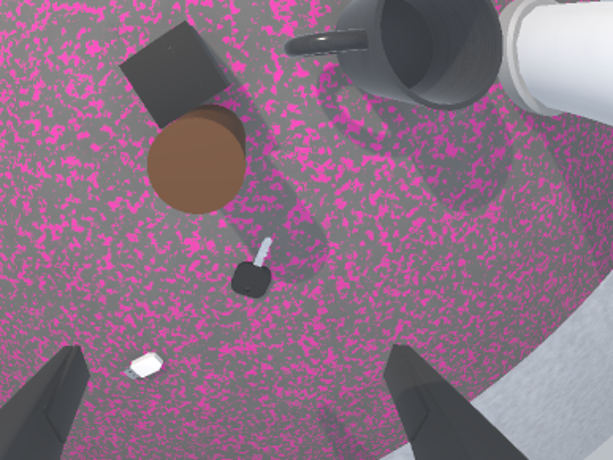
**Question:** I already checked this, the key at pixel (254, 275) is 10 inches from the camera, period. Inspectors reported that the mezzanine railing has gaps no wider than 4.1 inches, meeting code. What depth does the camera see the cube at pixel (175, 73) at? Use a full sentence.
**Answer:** The distance from the camera to the cube at pixel (175, 73) is 6.3 inches.

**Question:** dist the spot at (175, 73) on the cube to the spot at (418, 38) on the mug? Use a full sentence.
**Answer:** Measured point to point, the spot at (175, 73) on the cube and the spot at (418, 38) on the mug are 5.8 inches apart.

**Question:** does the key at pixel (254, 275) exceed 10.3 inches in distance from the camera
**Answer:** nope

